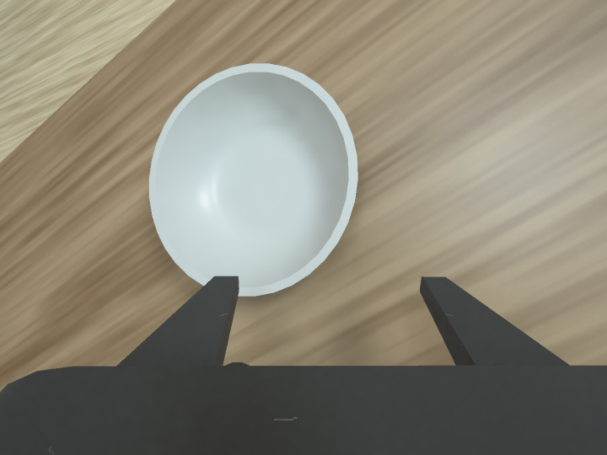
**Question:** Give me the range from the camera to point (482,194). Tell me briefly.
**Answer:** Looks like 5.6 inches.

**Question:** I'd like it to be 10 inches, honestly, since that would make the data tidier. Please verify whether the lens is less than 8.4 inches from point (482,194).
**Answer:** Yep.

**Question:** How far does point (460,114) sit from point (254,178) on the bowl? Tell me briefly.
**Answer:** Around 3.2 inches.

